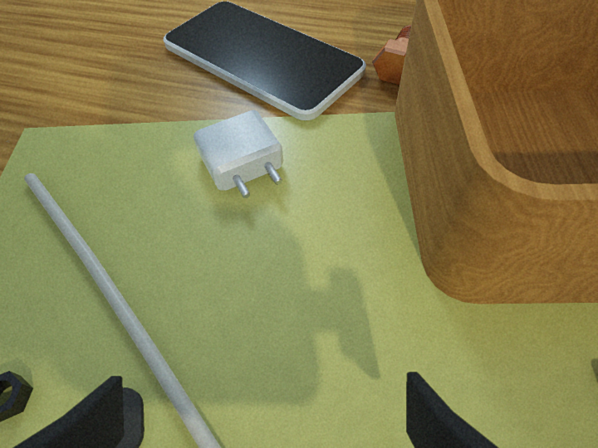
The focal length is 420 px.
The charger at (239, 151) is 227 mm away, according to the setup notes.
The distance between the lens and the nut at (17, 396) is 170 mm.
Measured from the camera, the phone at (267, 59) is 293 mm away.
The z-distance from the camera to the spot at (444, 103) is 168 mm.
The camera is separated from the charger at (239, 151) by 227 mm.
